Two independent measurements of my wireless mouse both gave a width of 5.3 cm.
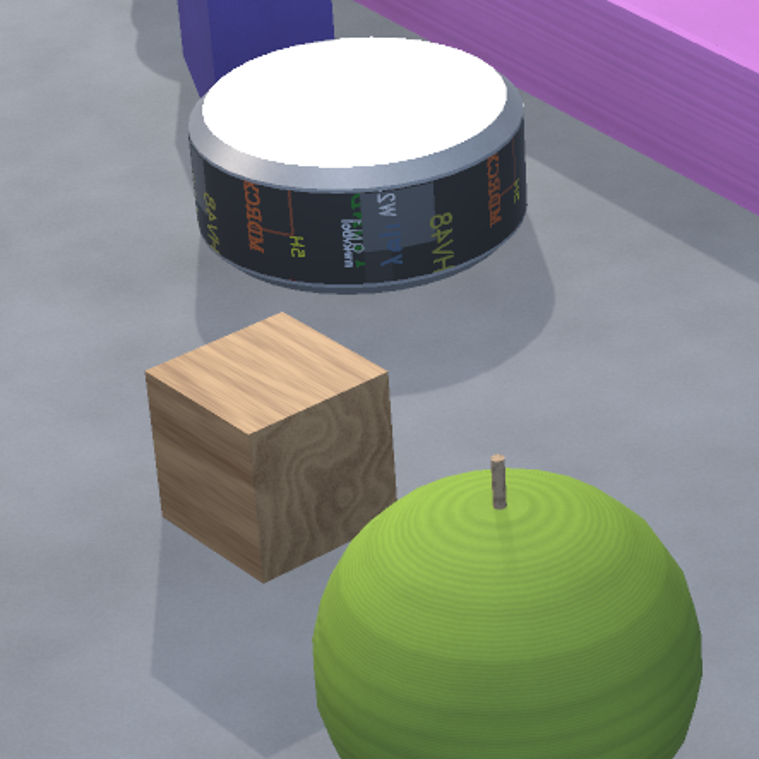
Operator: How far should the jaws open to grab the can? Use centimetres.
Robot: 8.3 cm
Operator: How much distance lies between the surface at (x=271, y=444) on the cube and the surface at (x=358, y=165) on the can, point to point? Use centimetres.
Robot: 12.6 cm
